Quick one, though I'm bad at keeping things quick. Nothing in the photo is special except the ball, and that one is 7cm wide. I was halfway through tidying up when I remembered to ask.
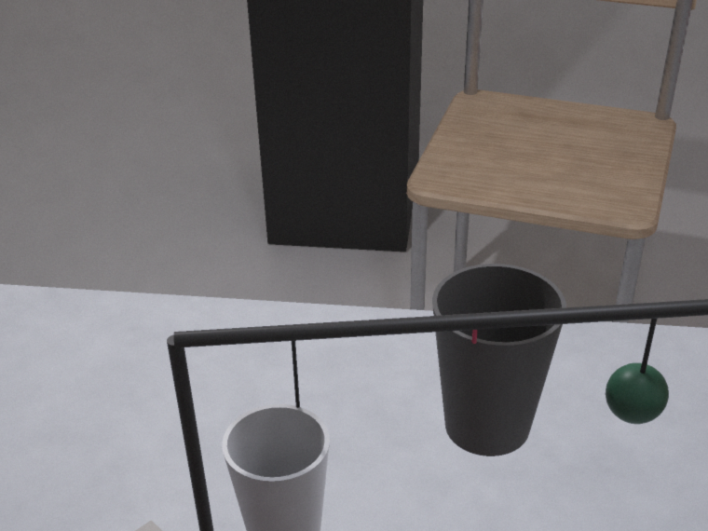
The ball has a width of 7cm.
